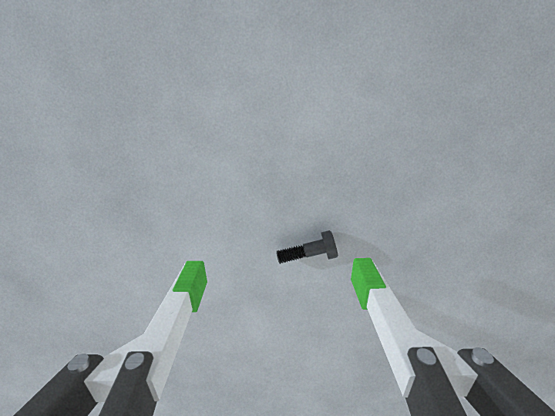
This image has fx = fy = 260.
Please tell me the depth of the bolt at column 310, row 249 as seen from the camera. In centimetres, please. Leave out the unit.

13.7

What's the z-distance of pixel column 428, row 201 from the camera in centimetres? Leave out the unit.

13.7

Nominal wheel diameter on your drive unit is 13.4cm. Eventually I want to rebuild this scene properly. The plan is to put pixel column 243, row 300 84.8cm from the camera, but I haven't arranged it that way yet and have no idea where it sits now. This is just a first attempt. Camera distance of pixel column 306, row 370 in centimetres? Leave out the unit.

19.6

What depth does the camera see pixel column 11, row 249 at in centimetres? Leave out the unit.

15.1

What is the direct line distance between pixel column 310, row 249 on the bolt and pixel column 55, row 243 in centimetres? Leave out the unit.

14.7

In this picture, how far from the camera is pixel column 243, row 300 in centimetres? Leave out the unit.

16.7

